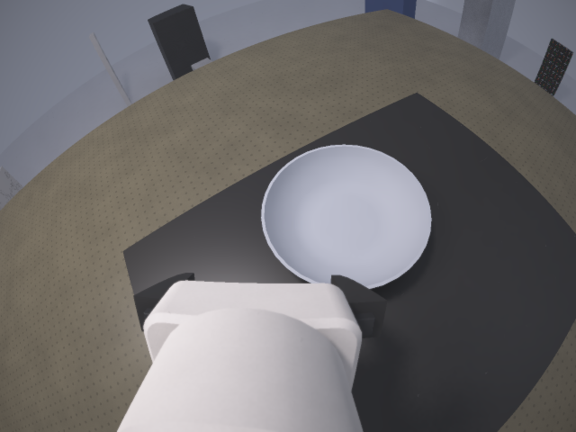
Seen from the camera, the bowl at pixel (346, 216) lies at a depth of 297 mm.
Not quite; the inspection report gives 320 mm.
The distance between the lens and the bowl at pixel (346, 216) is 320 mm.
